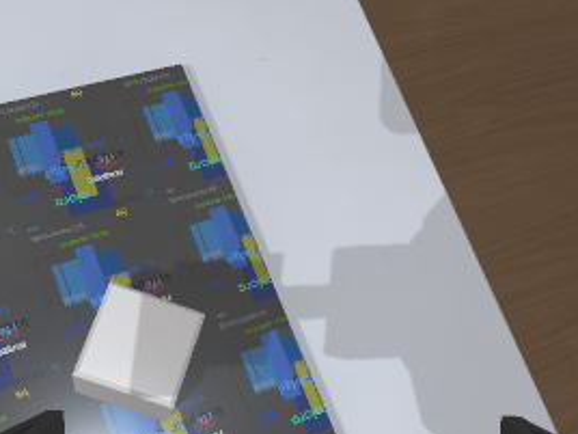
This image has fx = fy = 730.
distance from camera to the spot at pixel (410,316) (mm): 311
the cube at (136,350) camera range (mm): 230
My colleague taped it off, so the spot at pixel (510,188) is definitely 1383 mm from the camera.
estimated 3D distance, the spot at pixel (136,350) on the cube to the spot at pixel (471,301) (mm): 143
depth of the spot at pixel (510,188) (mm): 1383
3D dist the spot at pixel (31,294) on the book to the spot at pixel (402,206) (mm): 149
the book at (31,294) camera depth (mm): 239
